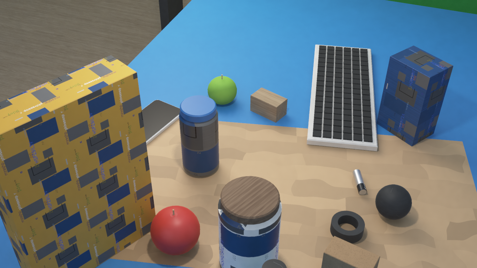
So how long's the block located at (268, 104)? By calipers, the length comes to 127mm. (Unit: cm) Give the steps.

Actual size = 12.7 cm, as given
Answer: 12.7 cm
